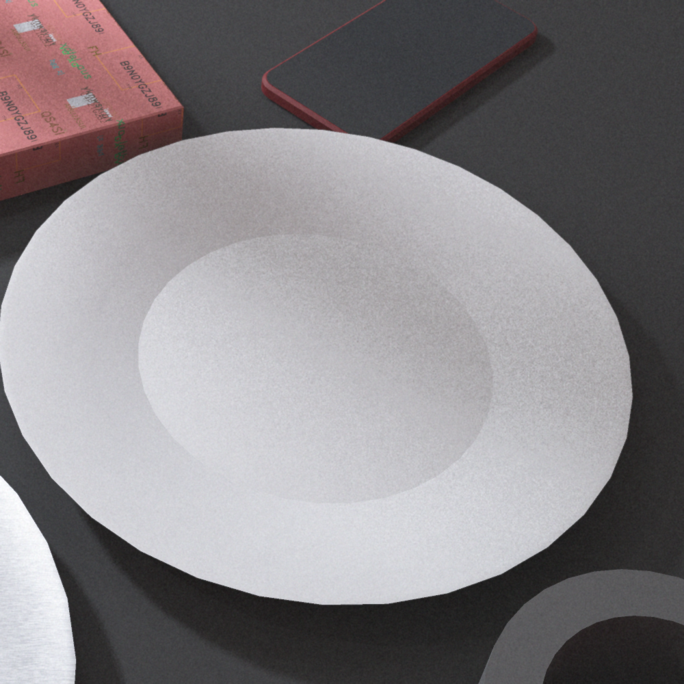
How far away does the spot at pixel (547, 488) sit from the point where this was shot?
Around 52.6 centimeters
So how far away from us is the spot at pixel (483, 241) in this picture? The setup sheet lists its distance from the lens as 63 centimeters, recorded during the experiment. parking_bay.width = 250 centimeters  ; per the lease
63 centimeters
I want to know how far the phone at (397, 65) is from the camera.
Around 71.8 centimeters
